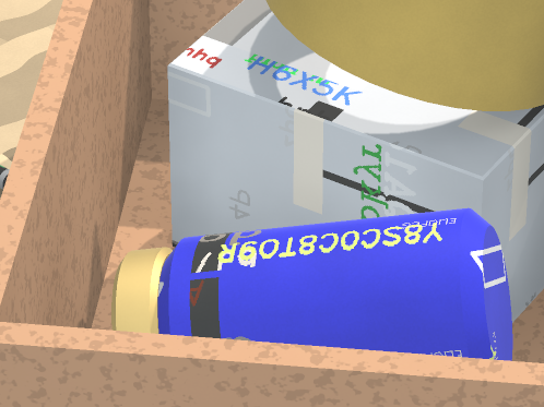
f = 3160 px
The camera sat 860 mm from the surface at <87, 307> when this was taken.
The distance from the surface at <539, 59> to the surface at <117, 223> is 146 mm.
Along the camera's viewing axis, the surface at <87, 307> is 860 mm out.
